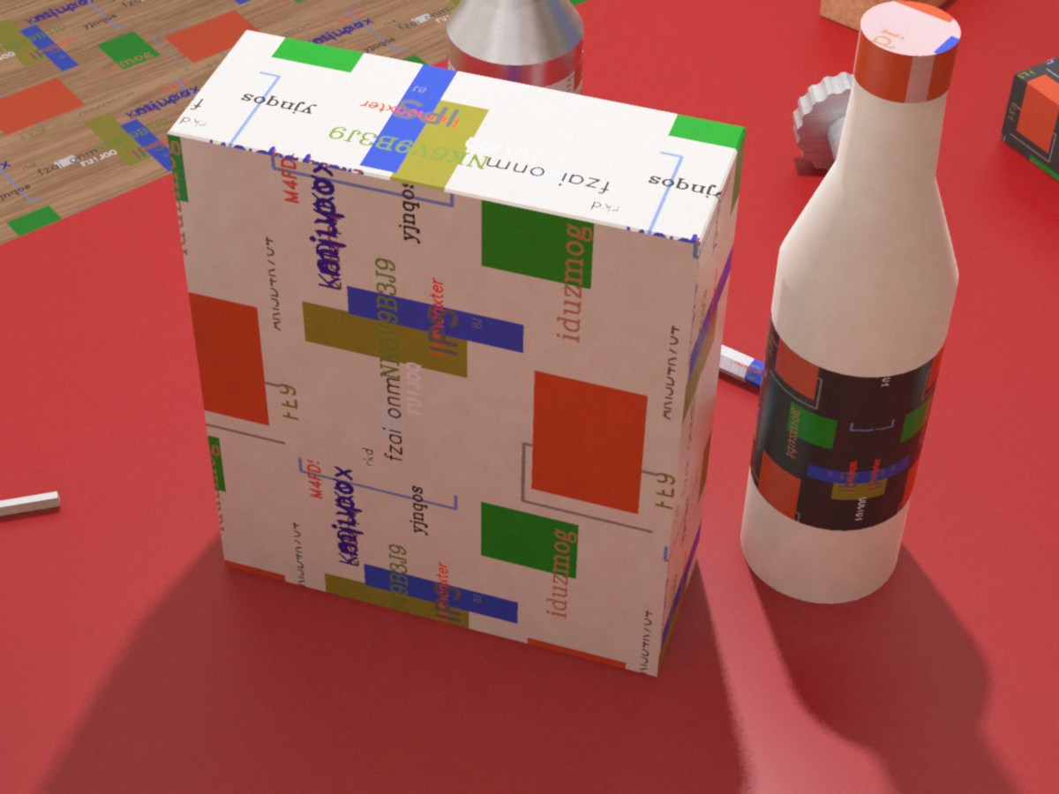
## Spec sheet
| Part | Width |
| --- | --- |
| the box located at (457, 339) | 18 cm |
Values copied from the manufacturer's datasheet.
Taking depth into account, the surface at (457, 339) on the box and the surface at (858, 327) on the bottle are 13 cm apart.
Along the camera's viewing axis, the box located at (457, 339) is 62 cm out.
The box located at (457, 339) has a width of 18 cm.
